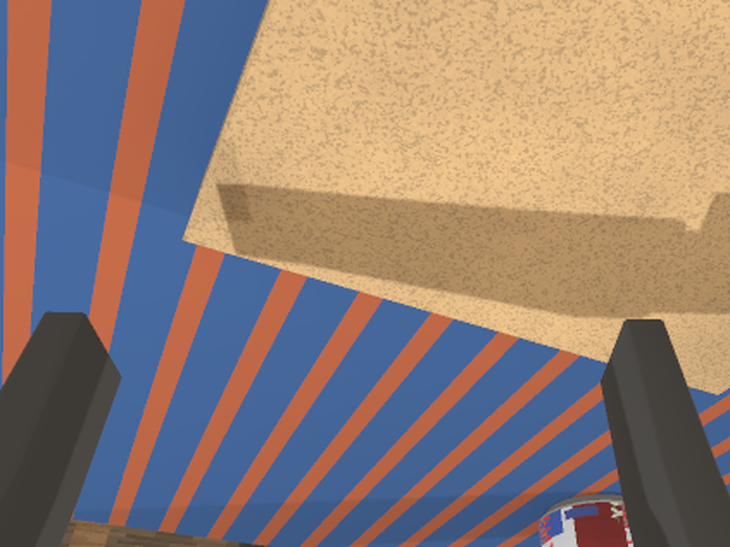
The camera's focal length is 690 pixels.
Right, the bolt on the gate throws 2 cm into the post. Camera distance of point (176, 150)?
16.4 cm

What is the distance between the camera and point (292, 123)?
12.7 cm

